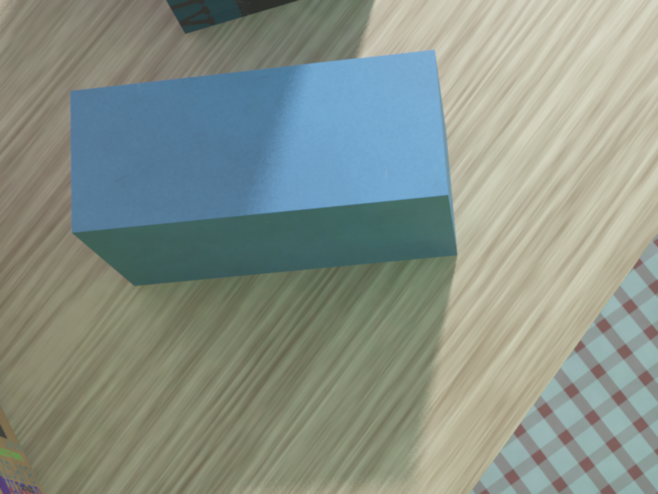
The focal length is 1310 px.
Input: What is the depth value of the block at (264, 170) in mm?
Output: 319
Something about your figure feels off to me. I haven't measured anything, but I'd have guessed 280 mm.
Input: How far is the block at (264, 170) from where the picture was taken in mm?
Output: 319
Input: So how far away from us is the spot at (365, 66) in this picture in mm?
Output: 323
